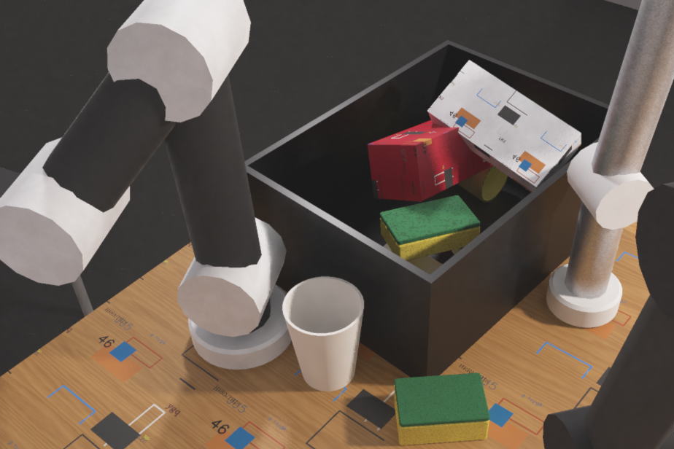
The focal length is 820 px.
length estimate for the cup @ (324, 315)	12.7 centimetres.
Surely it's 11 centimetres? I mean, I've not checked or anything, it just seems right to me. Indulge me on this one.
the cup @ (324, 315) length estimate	12.7 centimetres.
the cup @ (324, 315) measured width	7.9 centimetres.
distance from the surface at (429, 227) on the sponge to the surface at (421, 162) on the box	8.5 centimetres.
